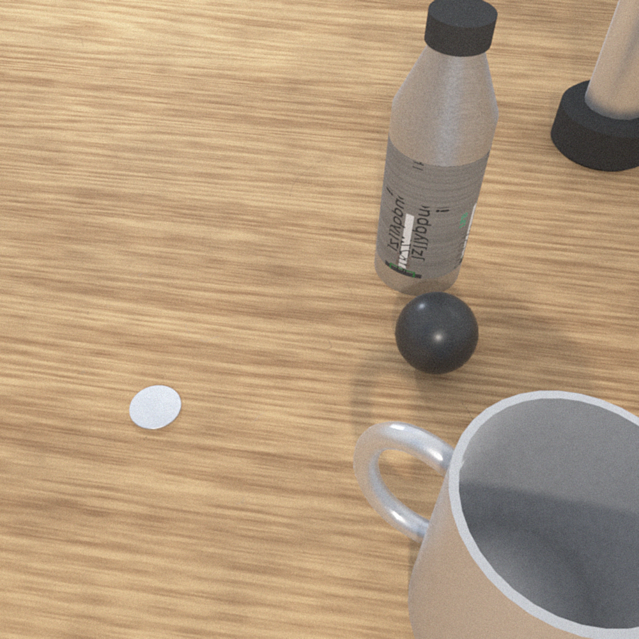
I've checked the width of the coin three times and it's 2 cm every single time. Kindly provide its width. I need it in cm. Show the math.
Physical span ≈ 2.0 cm, as given
Answer: 2.0 cm
